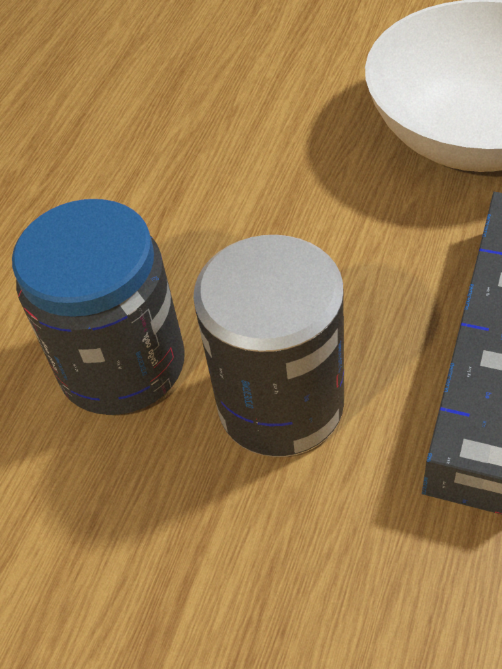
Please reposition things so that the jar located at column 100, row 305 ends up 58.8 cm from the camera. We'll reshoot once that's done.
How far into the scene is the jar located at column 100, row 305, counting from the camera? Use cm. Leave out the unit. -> 44.5
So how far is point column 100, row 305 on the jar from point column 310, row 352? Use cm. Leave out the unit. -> 10.9
